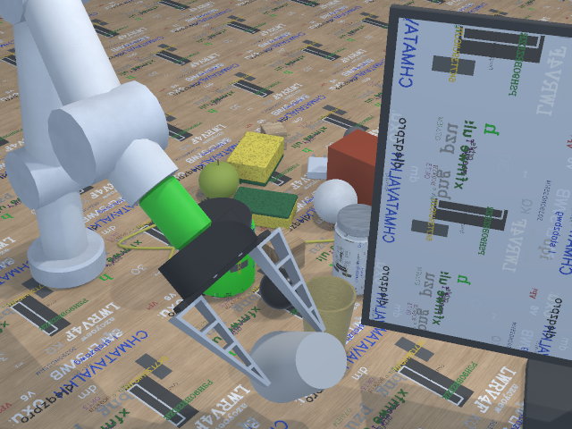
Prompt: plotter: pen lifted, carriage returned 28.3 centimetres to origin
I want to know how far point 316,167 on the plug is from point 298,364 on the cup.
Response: around 61.4 centimetres

